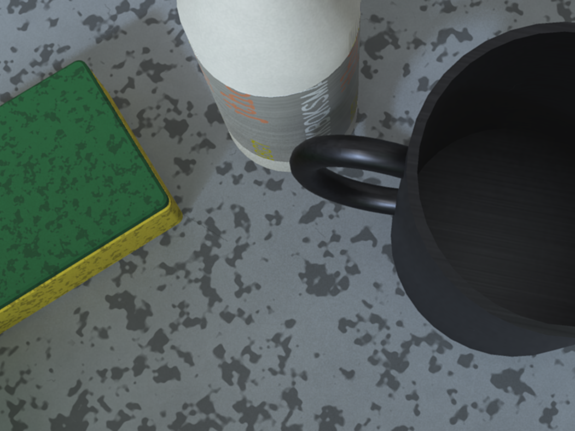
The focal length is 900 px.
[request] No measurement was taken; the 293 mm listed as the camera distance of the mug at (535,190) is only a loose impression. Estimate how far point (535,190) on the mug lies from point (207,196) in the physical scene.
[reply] 125 mm.
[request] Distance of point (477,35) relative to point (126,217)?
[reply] 155 mm.
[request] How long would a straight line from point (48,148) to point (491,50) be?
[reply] 159 mm.
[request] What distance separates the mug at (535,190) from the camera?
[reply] 337 mm.
